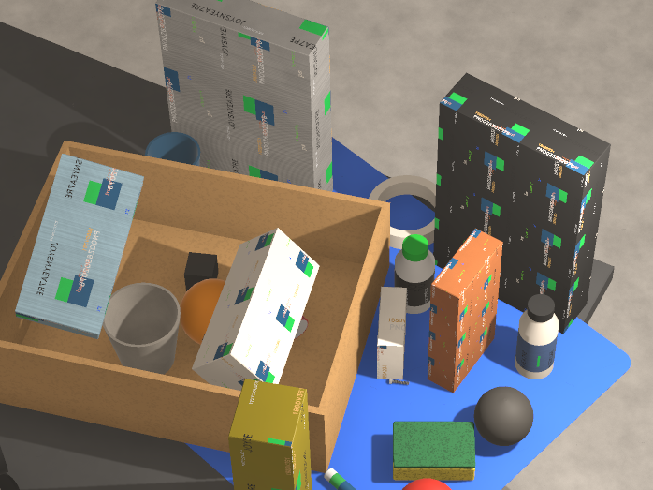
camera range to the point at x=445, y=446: 2.1m.
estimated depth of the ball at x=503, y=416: 2.1m.
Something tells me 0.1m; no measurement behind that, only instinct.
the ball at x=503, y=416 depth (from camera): 2.1m.
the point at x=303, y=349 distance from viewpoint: 2.2m.
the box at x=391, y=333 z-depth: 2.2m.
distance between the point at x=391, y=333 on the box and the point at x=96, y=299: 0.3m.
